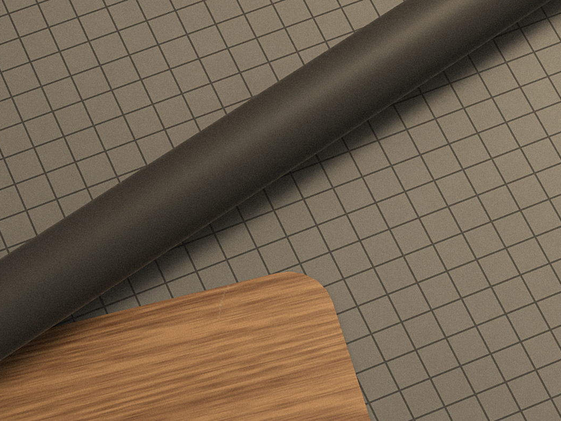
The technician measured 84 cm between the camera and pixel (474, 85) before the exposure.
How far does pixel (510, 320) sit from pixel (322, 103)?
10.6 cm.
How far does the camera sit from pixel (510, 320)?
79.2 cm.
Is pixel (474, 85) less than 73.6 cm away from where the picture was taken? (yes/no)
No.
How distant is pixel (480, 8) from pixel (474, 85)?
3.4 cm.
